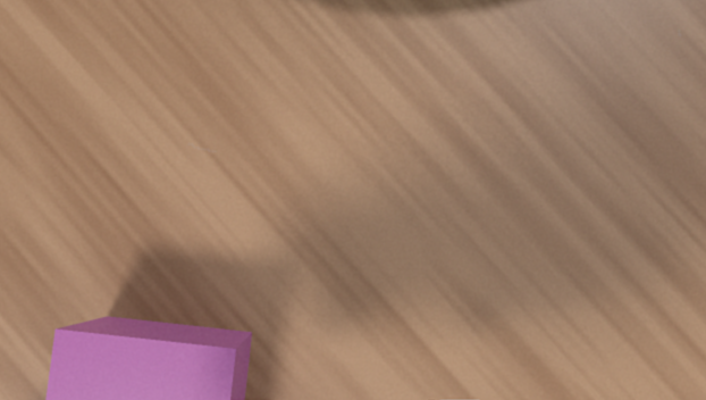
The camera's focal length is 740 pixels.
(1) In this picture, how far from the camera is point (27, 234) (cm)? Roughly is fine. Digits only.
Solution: 20
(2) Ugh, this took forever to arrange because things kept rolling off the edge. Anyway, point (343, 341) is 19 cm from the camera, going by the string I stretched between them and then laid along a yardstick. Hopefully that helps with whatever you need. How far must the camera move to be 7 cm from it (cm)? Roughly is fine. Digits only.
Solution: 12
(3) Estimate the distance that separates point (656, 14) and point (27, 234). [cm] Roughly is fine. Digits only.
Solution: 18
